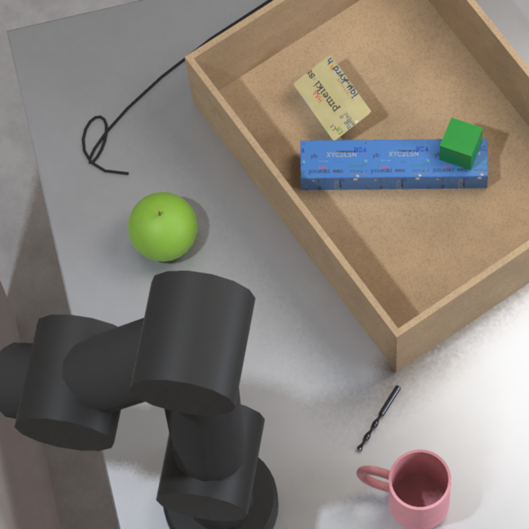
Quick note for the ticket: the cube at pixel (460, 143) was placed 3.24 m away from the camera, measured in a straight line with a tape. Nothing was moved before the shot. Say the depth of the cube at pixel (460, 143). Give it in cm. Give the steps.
Distance = 324.0 cm, as given
Answer: 324.0 cm
